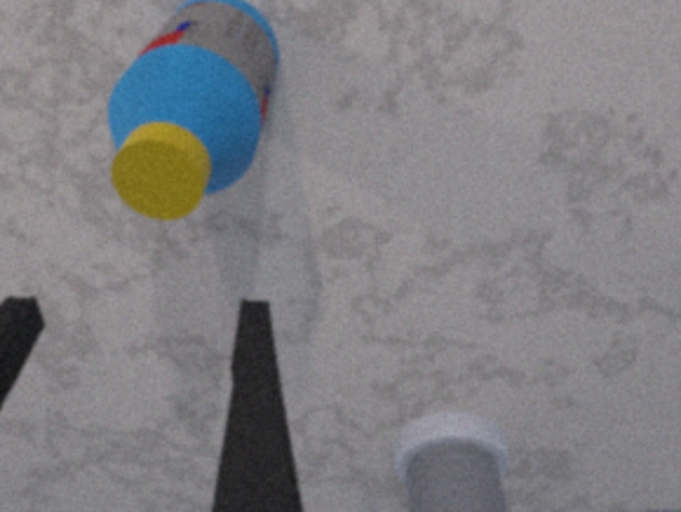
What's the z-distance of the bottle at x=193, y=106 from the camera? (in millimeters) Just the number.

194

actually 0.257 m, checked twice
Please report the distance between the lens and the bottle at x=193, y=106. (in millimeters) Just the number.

257

